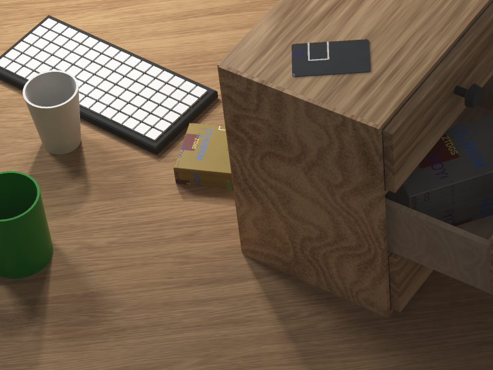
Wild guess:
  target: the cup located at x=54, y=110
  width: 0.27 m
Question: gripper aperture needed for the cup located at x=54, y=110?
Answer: 0.06 m

